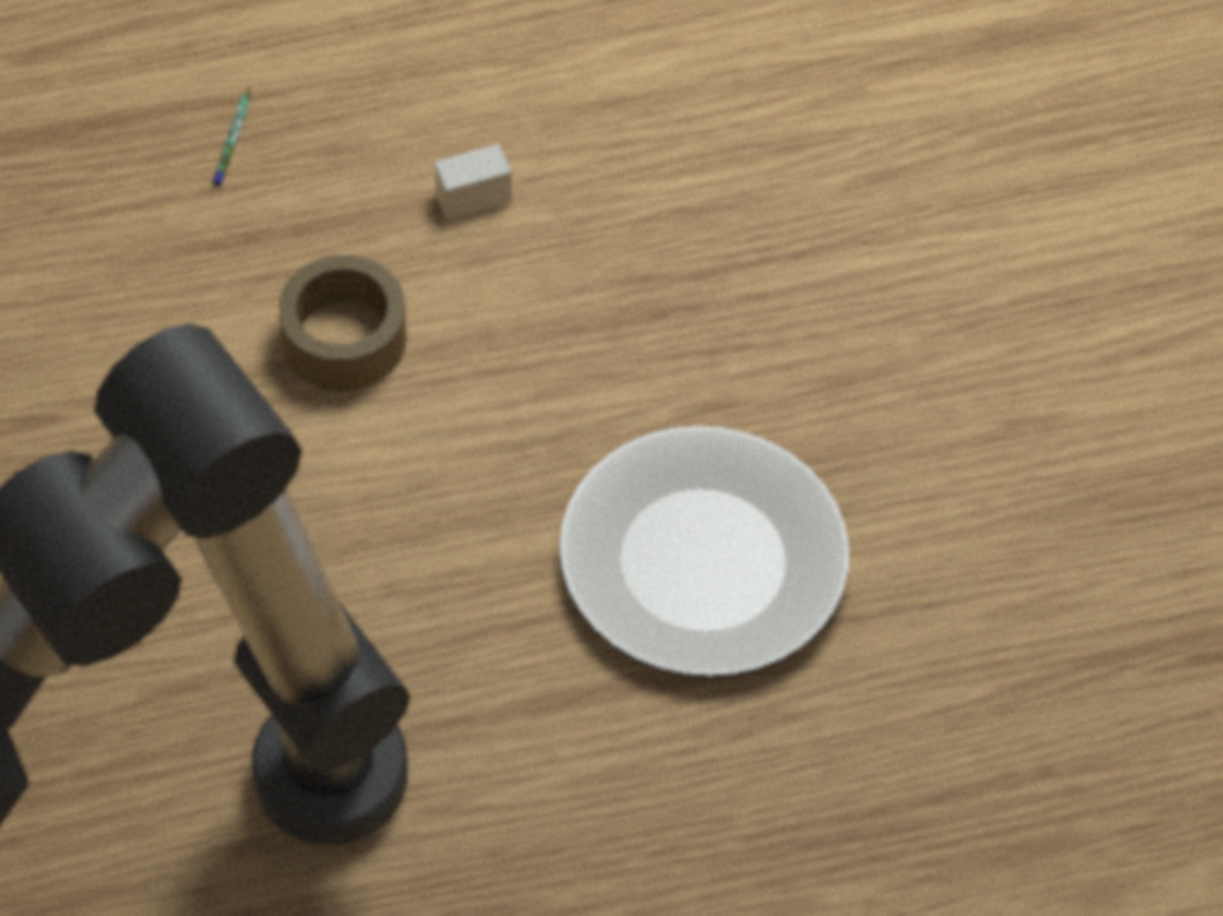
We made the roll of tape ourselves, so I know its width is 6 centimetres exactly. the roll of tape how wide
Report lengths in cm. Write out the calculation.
Physical size ≈ 6.0 cm (as stated)
So the width is 6.0 cm.
